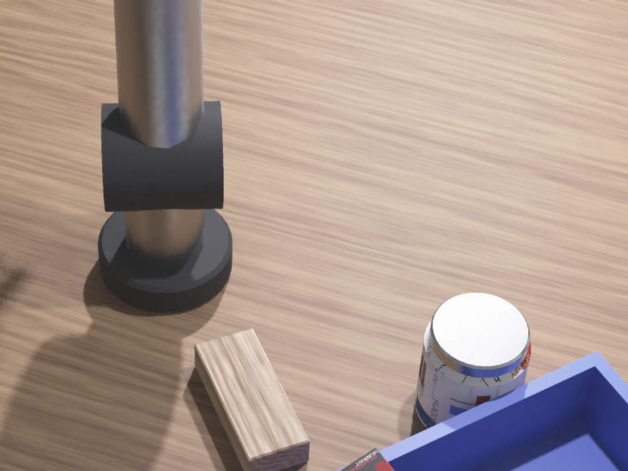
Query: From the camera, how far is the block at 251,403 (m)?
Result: 1.36m
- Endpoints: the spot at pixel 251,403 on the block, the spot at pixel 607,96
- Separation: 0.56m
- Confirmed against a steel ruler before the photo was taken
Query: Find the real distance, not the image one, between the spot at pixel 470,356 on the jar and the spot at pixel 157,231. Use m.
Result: 0.3m
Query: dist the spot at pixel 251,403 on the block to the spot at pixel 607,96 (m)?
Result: 0.56m
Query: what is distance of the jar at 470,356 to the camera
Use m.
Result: 1.28m
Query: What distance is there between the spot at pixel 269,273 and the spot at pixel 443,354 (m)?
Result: 0.25m
